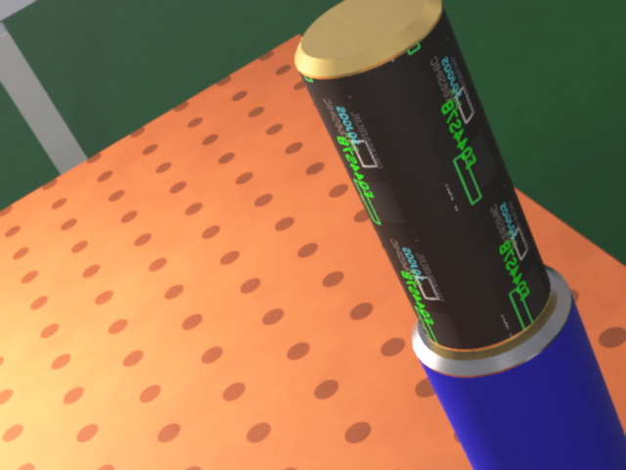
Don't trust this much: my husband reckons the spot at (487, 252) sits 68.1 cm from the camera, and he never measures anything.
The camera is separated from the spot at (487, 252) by 41.3 cm.
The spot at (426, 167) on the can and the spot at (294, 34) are 287.1 cm apart.
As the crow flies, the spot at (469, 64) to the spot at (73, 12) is 196.6 cm.
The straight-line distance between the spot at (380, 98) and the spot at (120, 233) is 81.8 cm.
